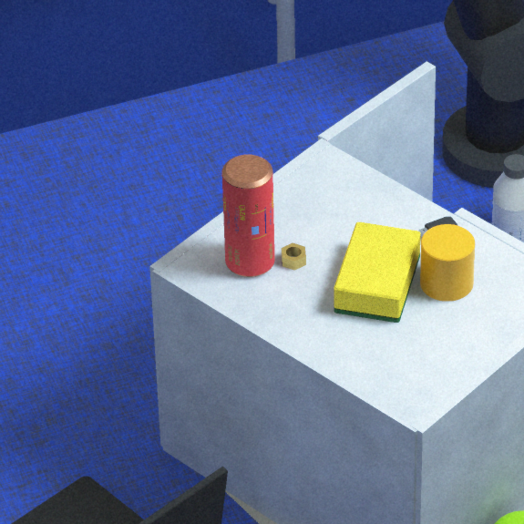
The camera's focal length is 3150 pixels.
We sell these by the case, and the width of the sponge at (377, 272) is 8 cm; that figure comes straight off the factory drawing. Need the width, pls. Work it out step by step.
Actual size = 8.0 cm (your figure)
So the width is 8.0 cm.
